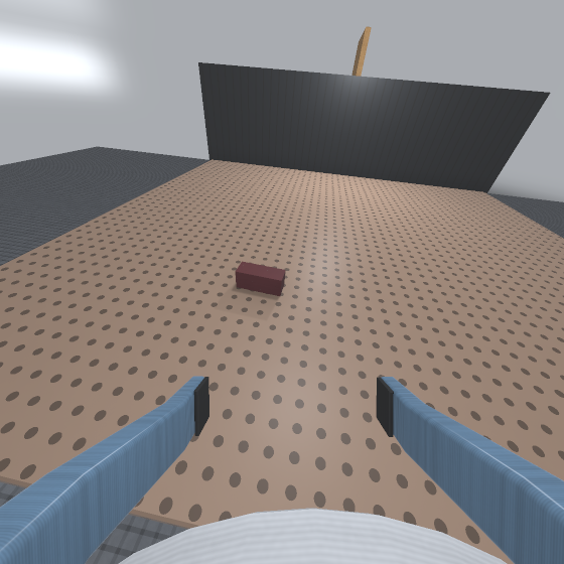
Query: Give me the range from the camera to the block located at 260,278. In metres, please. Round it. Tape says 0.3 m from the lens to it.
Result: 0.3
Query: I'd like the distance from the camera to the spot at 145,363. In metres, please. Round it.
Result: 0.22
